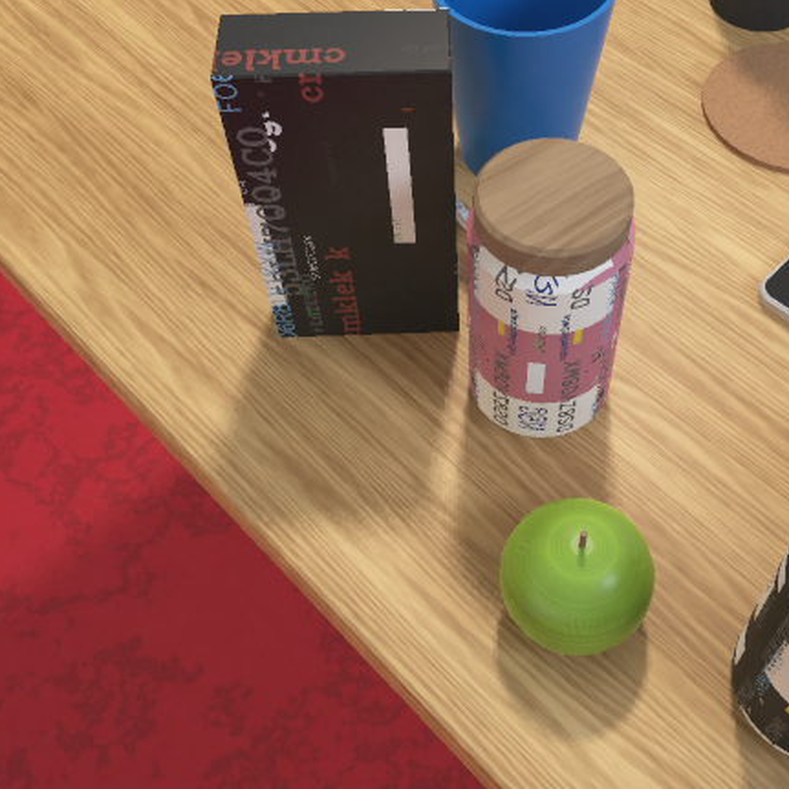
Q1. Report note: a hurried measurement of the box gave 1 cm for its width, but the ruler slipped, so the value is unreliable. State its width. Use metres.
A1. 0.086 m

